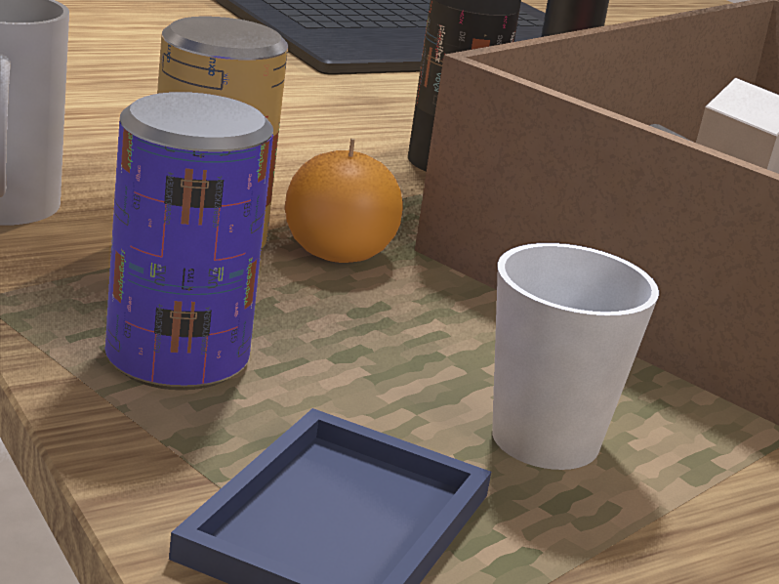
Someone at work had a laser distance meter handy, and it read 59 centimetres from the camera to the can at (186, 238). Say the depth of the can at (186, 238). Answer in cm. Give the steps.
Depth = 59.0 cm (from the question)
No estimate is needed, so the answer is 59.0 cm.
